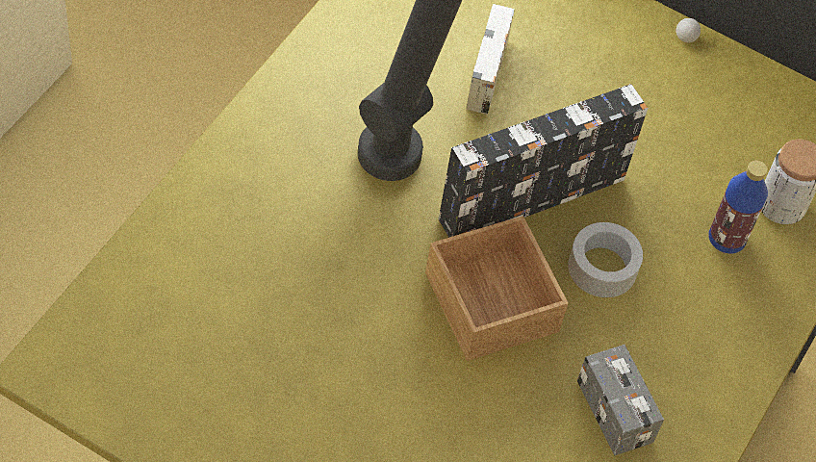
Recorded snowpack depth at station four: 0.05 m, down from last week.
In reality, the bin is 0.18 m wide.
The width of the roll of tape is 0.11 m.
